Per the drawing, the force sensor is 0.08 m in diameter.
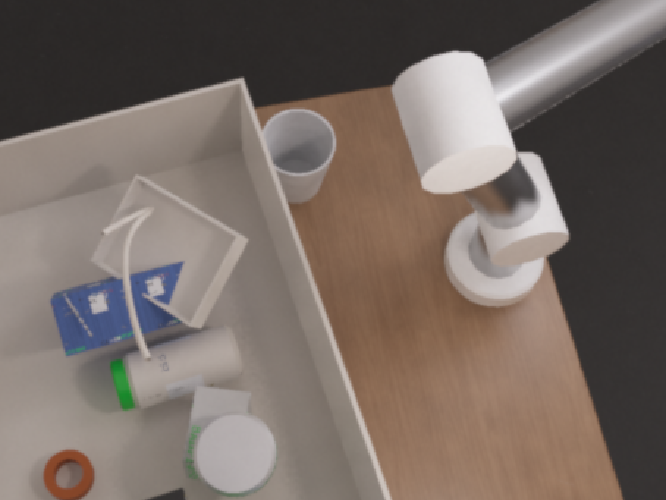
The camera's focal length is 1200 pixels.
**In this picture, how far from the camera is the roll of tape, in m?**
1.31 m

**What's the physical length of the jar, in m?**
0.14 m

